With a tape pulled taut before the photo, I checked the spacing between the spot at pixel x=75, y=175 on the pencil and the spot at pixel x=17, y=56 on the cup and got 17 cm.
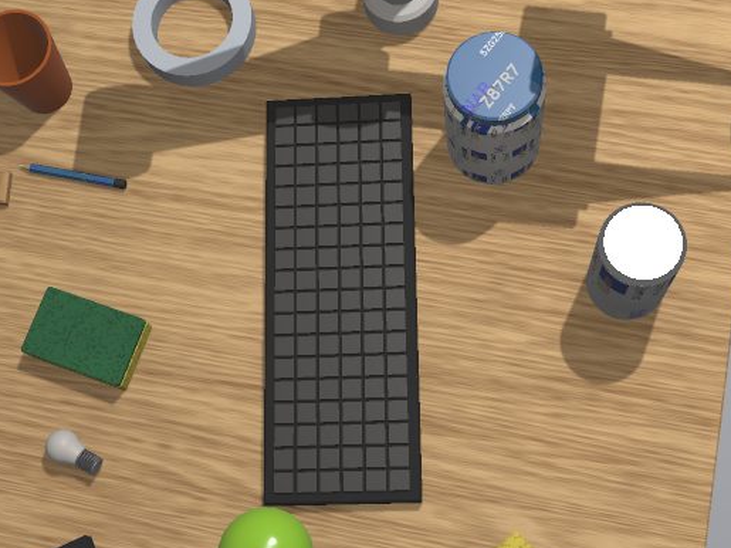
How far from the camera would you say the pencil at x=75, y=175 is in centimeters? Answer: Depth: 152.3 cm.
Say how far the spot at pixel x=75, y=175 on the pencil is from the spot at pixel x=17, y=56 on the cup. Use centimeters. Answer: Based on your figure, 17 cm.
